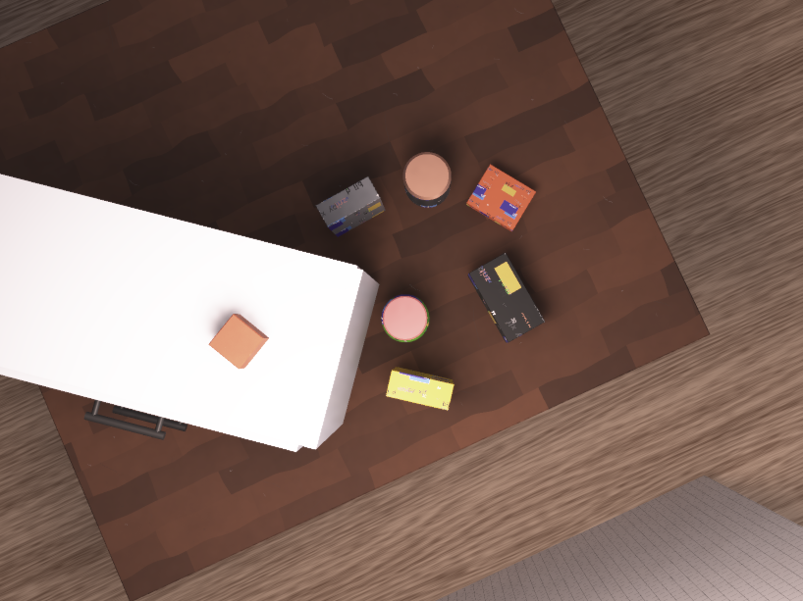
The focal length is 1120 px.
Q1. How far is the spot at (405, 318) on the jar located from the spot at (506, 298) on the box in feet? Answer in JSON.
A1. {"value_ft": 0.5}

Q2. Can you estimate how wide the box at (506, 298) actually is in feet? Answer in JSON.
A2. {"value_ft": 0.2}

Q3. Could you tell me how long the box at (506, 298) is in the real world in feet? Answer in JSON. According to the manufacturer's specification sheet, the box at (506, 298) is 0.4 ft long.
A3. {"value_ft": 0.4}

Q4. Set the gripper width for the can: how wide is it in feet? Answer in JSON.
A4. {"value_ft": 0.2}

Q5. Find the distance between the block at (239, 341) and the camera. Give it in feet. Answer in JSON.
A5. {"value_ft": 4.4}

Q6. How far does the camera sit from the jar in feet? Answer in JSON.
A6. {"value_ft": 5.4}

